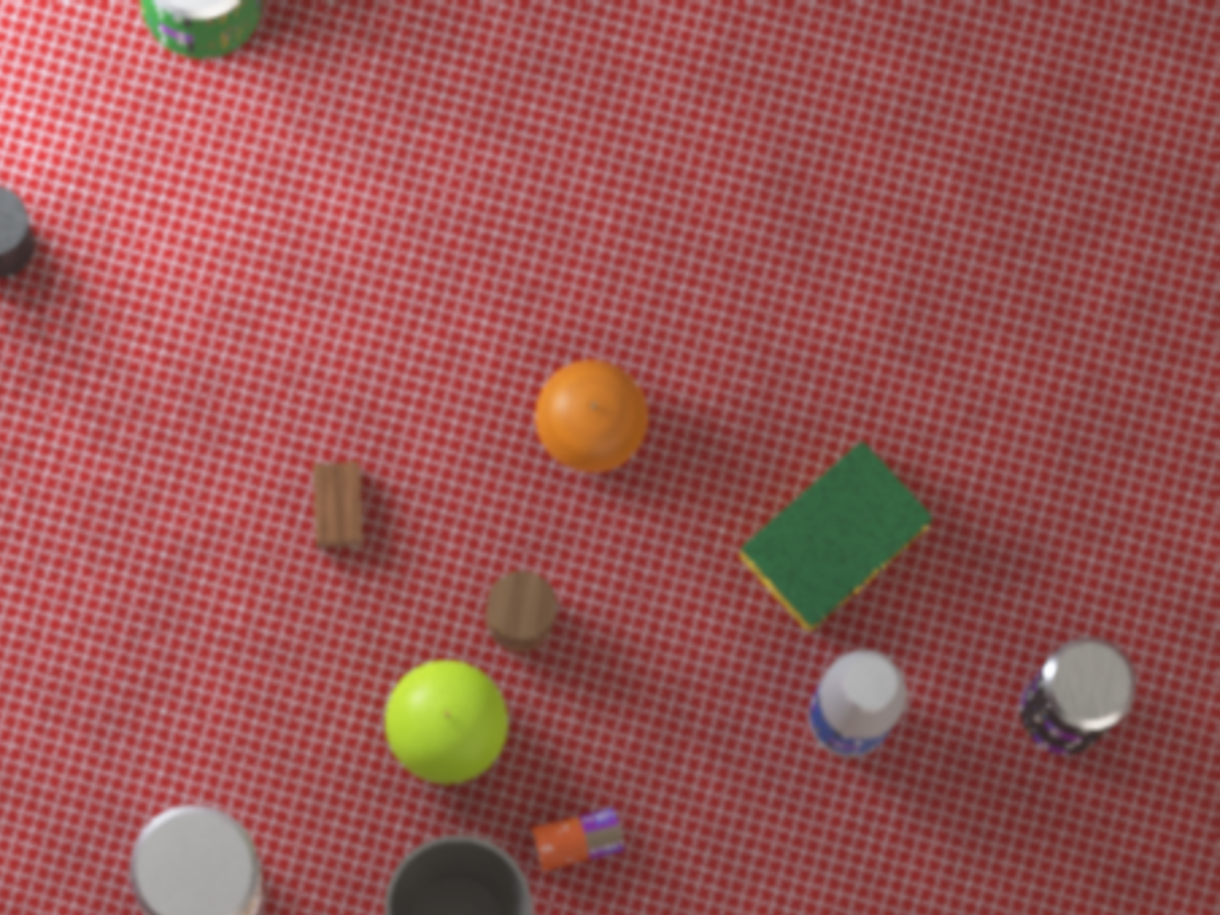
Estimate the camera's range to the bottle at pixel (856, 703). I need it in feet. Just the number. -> 11.1
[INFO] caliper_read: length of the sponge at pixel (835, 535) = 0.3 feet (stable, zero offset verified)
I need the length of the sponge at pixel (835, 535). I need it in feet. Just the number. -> 0.3
